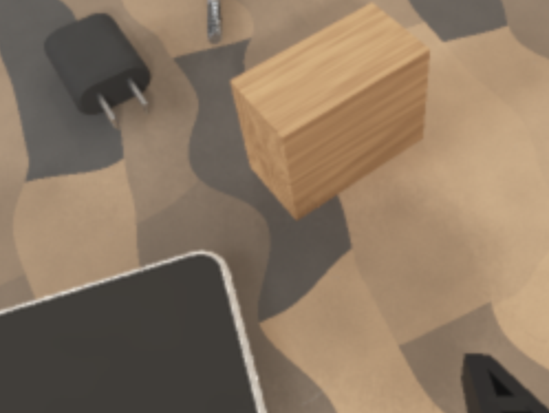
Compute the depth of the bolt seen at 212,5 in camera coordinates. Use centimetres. Somewhere near 29.8 centimetres.
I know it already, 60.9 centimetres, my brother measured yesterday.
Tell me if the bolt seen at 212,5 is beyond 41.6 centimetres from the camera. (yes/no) yes
